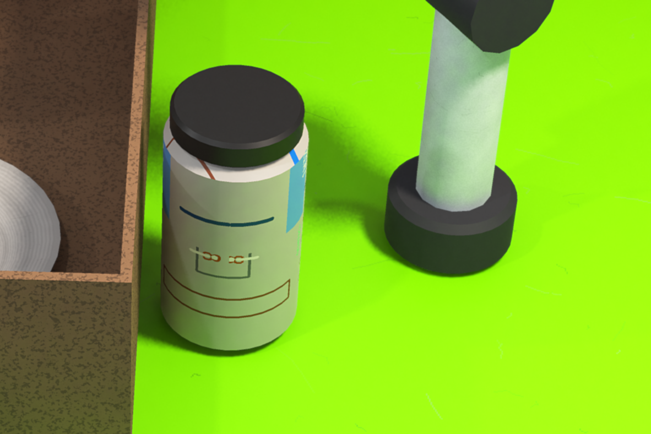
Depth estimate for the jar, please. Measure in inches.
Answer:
~44.4 inches
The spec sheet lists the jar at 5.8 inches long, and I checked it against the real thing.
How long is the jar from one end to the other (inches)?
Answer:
5.8 inches
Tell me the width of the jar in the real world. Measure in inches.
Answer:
~2.7 inches
